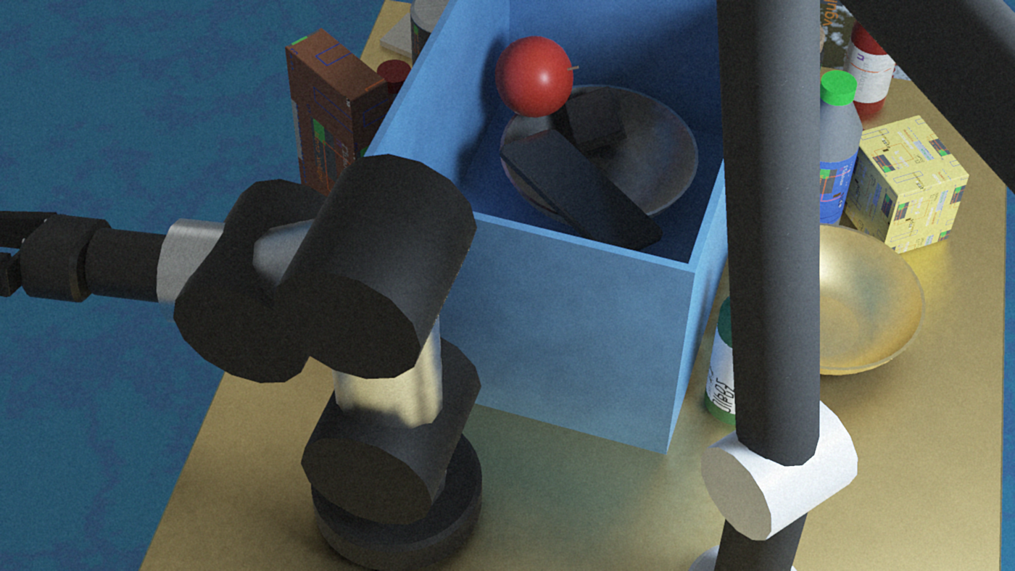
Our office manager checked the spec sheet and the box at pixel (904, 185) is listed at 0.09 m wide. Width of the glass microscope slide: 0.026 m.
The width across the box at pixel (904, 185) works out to 0.09 m.
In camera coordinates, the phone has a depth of 1.26 m.
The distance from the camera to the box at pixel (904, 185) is 1.26 m.
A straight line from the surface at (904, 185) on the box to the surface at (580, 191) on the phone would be 0.26 m long.
